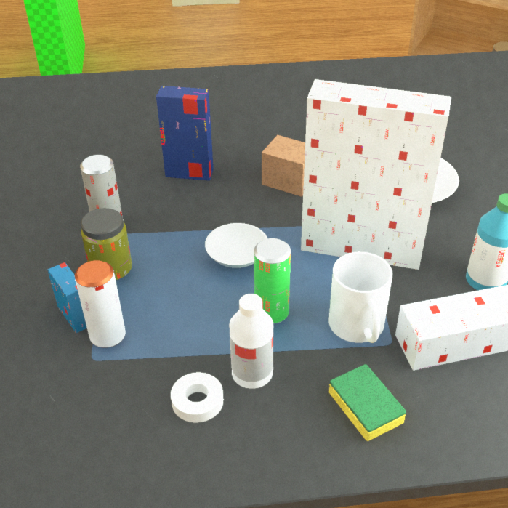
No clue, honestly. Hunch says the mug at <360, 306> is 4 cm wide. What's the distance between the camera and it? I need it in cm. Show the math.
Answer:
Physical span ≈ 8.2 cm
Endpoints: (330, 294), (387, 300)
Span in the image = √((387 − 330)² + (300 − 294)²) = 57 px
Focal length ≈ 750 px
Depth = focal length × physical span / span in the image = 750 × 8.2 / 57 = 107.9 cm
